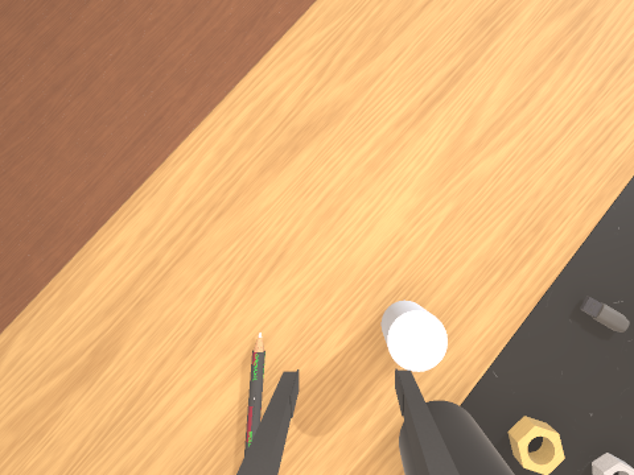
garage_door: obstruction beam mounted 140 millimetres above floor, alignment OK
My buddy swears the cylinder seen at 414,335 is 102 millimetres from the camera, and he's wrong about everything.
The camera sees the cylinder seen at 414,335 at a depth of 219 millimetres.
